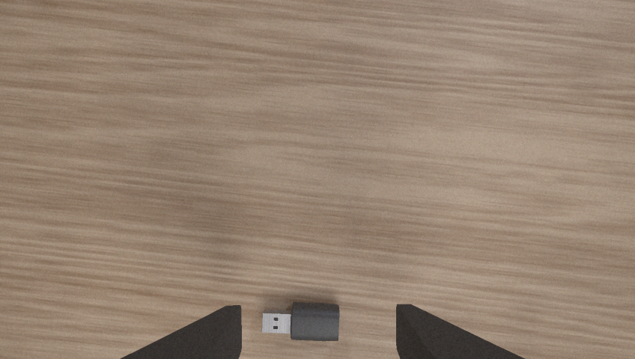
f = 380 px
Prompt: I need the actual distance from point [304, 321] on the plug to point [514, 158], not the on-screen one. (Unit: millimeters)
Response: 112 millimeters

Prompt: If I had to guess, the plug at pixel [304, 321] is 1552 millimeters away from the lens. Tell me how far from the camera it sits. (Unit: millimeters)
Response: 154 millimeters

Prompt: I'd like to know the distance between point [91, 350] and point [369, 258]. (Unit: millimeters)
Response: 128 millimeters

